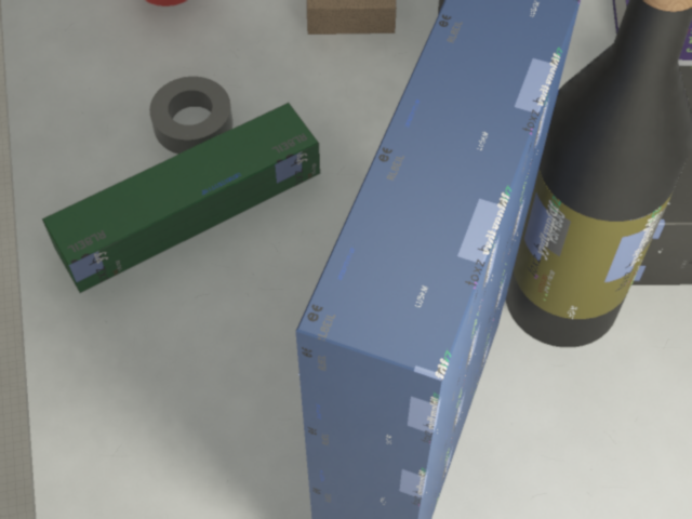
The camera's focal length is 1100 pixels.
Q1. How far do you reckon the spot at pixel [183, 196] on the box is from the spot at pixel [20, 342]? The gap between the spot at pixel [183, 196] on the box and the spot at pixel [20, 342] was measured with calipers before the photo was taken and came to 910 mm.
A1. I get 910 mm.

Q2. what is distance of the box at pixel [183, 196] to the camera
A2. That's 716 mm.

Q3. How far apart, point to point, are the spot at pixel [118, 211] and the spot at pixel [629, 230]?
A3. 322 mm

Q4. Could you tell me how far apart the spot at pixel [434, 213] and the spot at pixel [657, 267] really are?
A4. 344 mm

